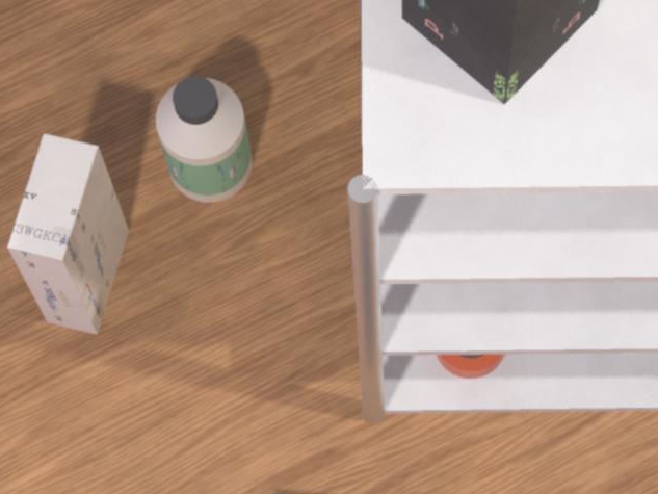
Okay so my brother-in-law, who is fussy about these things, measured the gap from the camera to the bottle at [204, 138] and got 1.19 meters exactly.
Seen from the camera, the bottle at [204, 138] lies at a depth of 1.19 meters.
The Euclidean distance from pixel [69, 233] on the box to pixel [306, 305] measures 0.18 meters.
